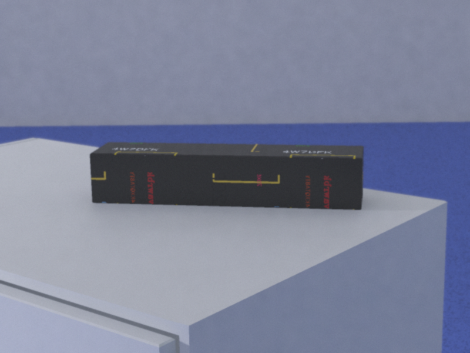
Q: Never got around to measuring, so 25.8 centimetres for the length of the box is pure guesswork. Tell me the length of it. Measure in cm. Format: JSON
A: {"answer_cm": 20.6}
